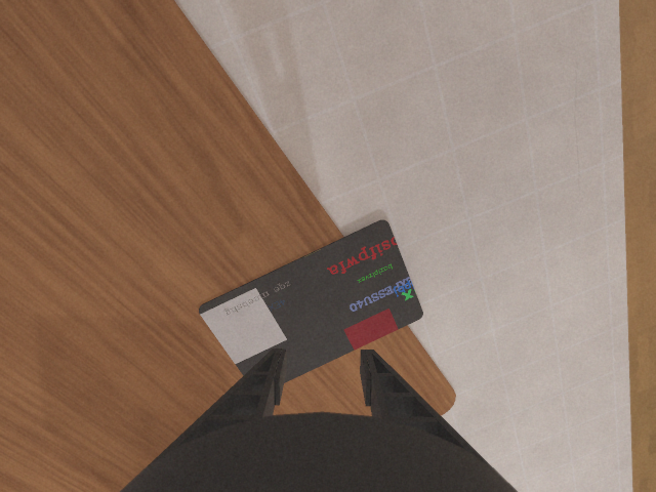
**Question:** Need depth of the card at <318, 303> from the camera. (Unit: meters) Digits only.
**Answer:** 0.168

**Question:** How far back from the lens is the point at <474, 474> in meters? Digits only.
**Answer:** 0.047

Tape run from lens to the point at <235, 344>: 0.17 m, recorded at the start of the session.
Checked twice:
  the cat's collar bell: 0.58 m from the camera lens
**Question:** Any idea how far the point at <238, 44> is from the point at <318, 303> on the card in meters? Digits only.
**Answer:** 0.103

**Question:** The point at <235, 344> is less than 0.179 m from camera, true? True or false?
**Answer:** true

